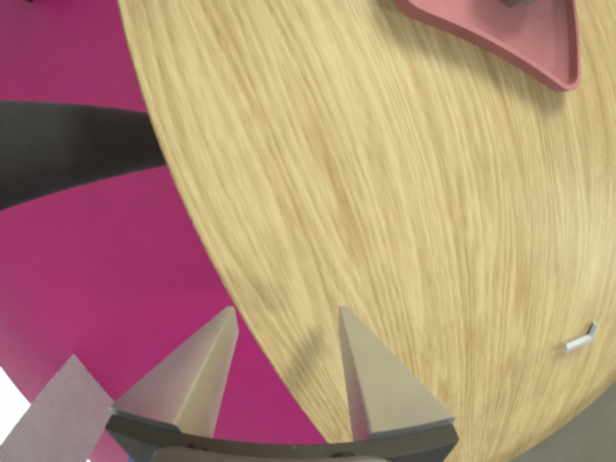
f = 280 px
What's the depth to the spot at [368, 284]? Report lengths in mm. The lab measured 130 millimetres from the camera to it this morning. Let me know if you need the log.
130 millimetres
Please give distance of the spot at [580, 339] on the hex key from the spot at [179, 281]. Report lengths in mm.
1299 millimetres
